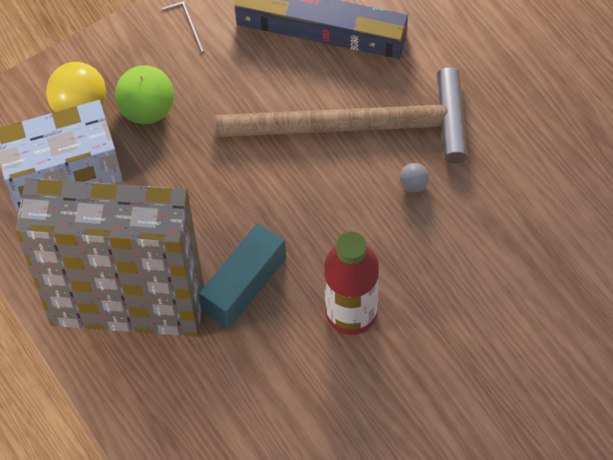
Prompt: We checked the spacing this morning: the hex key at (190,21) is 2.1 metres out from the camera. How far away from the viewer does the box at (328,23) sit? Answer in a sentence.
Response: The camera is 2.05 metres from the box at (328,23).

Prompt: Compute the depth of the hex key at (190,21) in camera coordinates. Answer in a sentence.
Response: That's given as 2.1 metres.

